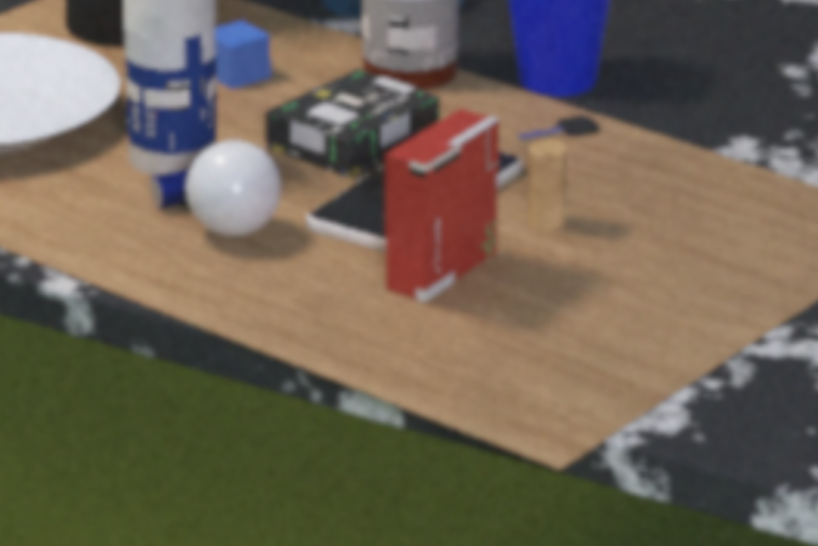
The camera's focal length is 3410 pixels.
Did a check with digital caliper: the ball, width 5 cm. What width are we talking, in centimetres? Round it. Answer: 5 cm
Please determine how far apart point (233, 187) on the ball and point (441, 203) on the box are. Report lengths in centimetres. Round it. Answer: 12 cm
